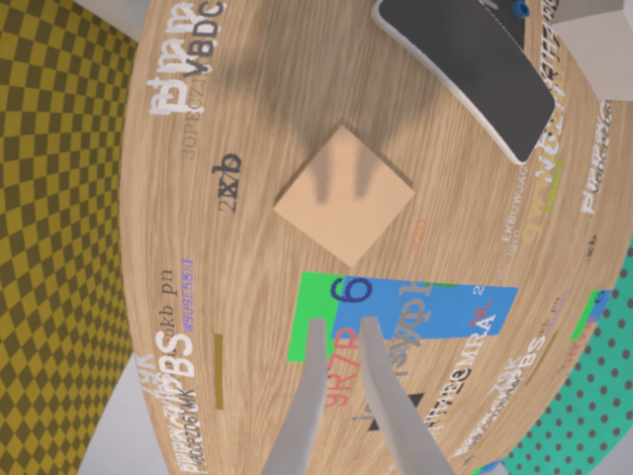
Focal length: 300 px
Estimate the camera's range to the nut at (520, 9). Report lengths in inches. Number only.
5.2

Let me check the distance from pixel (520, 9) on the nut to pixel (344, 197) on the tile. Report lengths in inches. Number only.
7.7

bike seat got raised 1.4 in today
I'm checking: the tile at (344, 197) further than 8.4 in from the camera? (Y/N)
N

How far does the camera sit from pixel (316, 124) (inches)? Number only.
6

